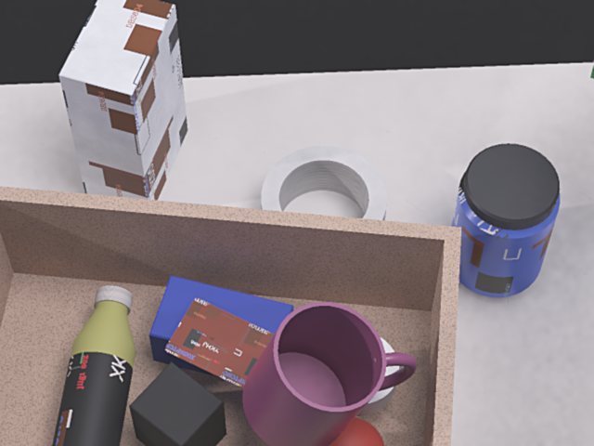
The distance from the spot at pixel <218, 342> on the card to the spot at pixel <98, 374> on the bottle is 0.096 meters.
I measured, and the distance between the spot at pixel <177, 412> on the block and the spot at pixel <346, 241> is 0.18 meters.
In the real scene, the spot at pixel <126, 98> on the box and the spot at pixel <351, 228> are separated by 0.195 meters, point to point.
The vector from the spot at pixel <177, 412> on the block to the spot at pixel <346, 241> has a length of 0.18 meters.
